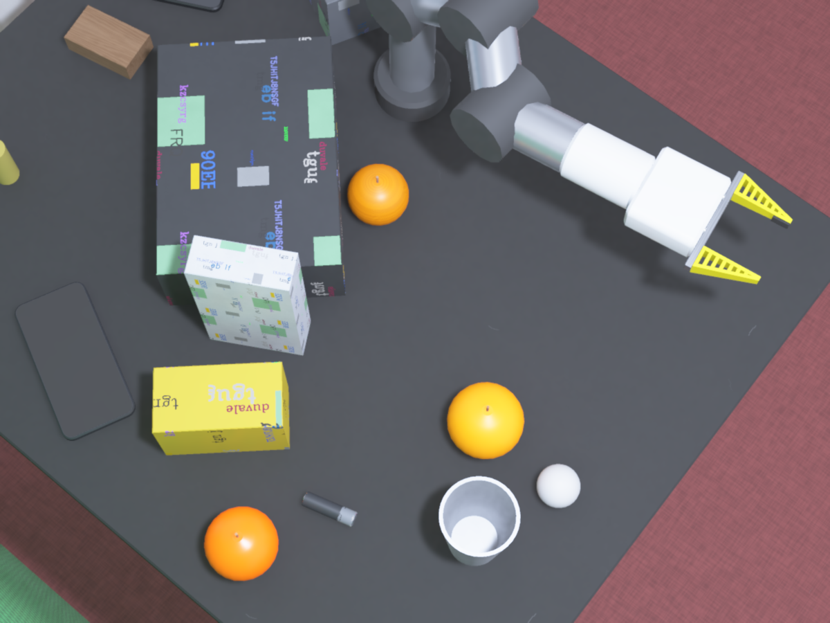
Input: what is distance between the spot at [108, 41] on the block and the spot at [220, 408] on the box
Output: 0.44 m
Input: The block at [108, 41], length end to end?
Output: 0.08 m
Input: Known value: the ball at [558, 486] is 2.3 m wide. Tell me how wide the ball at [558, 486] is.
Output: About 0.04 m, going by the photo. Is 2.3 m a typo?
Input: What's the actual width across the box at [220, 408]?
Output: 0.12 m
